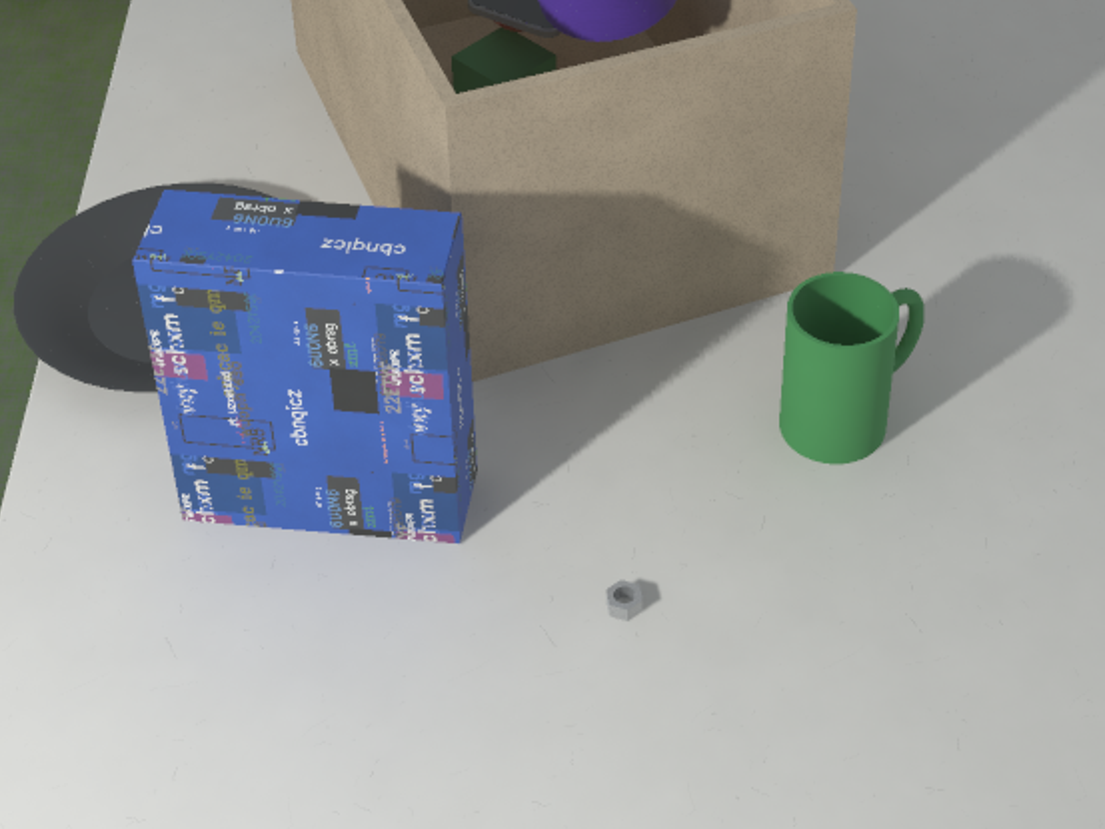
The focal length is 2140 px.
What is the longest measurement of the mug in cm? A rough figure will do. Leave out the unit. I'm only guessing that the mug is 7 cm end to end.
12
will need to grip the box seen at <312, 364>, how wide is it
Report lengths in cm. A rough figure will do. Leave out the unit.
17
